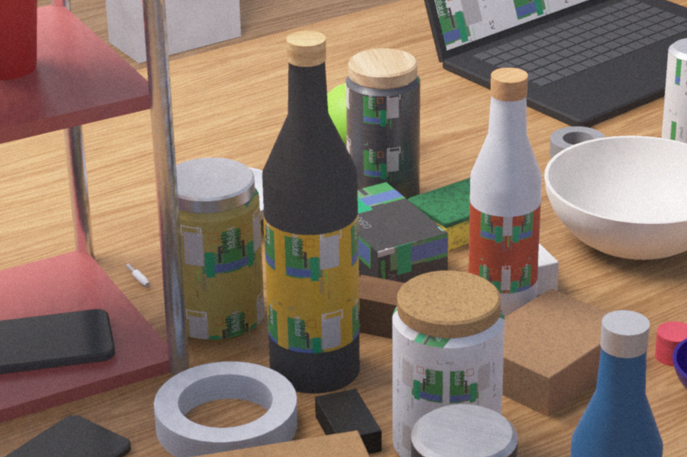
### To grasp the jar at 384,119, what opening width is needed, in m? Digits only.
0.07

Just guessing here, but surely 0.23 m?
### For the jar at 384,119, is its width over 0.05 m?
Yes.

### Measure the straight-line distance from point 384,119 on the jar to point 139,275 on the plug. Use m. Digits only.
0.27

